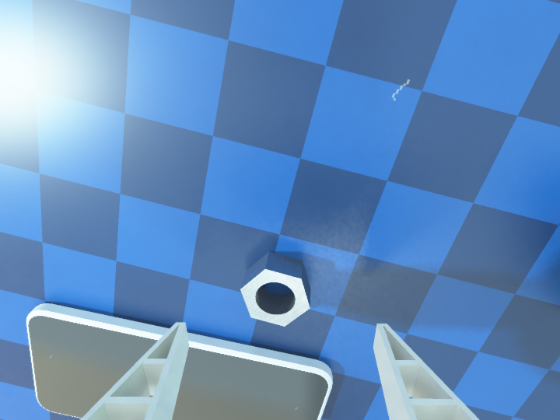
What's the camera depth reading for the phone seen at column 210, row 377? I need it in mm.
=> 190 millimeters
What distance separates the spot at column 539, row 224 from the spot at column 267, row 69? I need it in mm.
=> 118 millimeters
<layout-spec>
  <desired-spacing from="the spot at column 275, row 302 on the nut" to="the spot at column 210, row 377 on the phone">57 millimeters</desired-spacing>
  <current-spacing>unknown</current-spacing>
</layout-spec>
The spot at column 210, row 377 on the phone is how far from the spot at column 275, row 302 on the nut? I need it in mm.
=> 56 millimeters
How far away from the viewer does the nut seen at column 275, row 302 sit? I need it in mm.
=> 170 millimeters
